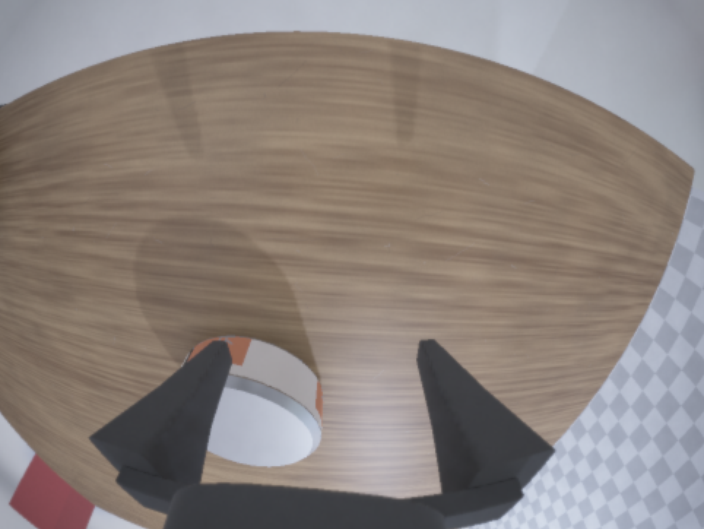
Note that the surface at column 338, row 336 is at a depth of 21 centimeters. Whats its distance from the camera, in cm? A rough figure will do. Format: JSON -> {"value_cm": 21}
